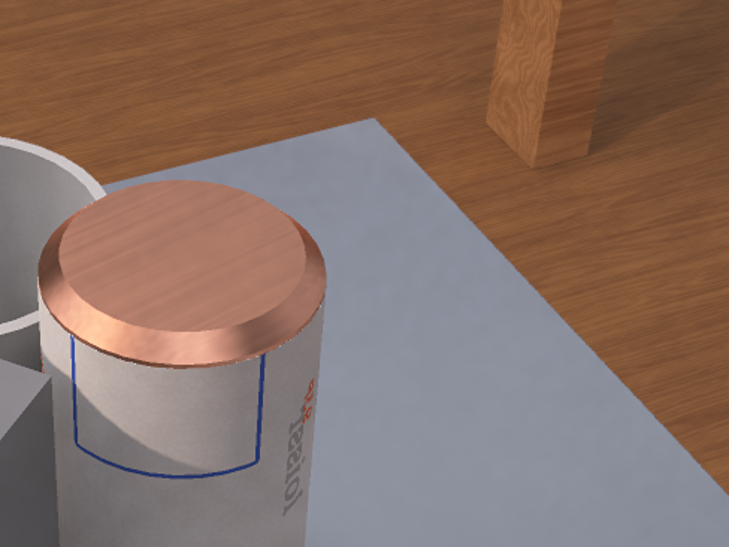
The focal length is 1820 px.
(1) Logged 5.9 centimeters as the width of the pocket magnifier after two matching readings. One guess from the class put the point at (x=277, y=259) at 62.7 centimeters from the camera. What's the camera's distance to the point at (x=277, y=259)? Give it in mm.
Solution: around 332 mm
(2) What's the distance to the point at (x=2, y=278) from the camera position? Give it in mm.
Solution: around 419 mm
